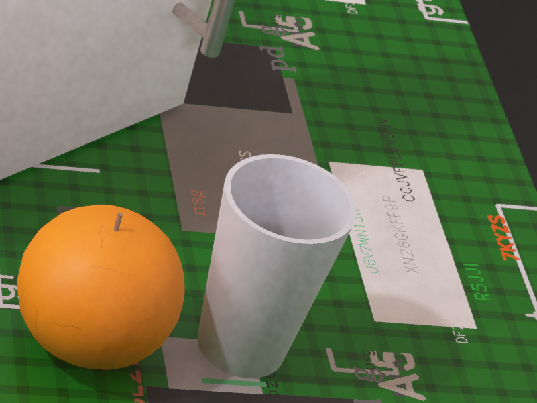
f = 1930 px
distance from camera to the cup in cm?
around 92.6 centimetres
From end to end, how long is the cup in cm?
around 11.4 centimetres
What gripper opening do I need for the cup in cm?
around 5.7 centimetres
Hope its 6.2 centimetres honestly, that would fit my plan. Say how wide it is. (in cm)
around 5.7 centimetres
